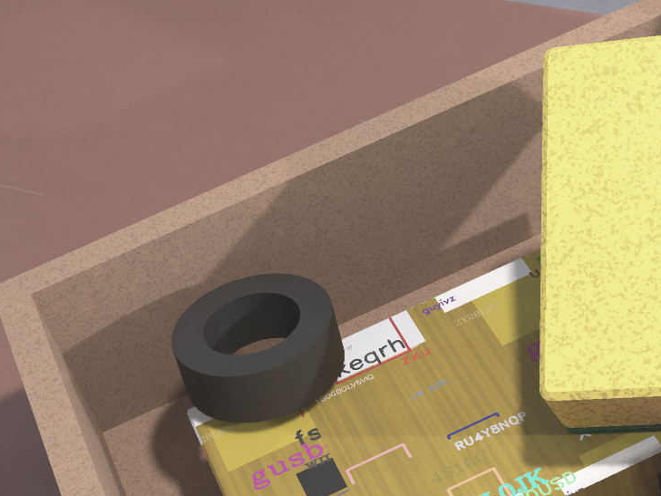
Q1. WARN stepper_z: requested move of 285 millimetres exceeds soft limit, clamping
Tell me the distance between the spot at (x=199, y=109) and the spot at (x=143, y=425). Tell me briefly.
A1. Approximately 178 millimetres.

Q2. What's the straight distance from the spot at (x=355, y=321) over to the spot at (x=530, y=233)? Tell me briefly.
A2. Roughly 72 millimetres in a straight line.

